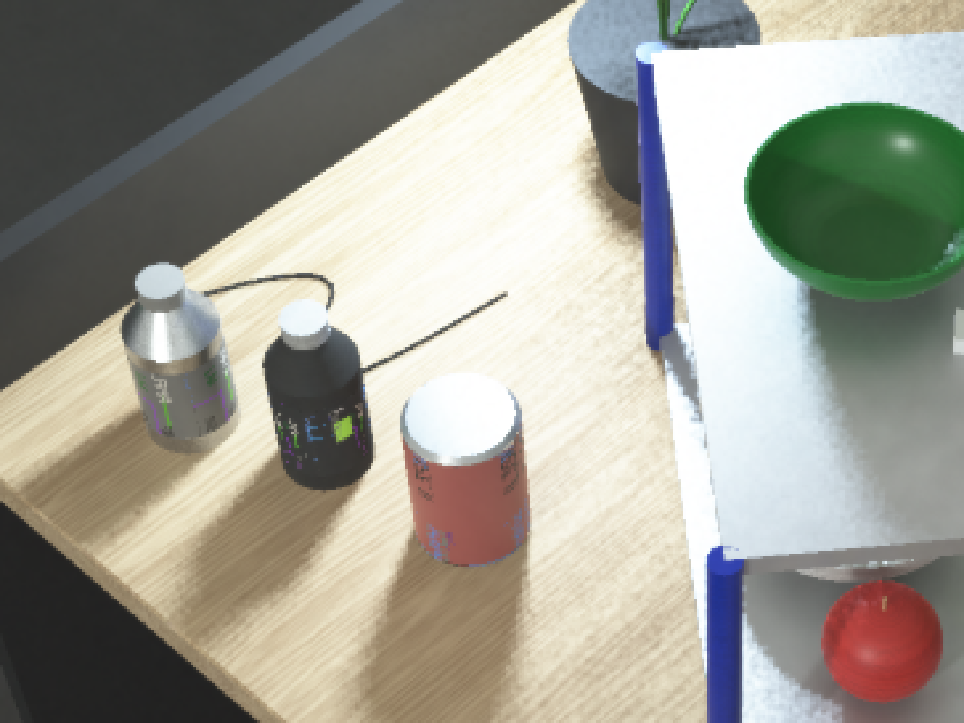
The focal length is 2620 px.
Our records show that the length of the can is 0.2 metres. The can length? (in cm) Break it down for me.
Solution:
Actual size: about 20.0 cm (from the question)
No estimate is needed, so the answer is 20.0 cm.
